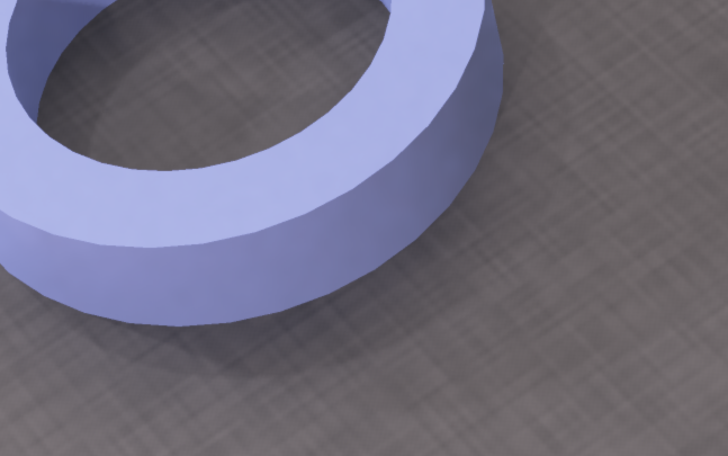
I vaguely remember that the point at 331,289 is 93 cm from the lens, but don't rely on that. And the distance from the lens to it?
66 cm.

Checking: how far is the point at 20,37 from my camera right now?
69 cm.

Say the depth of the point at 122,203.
65 cm.

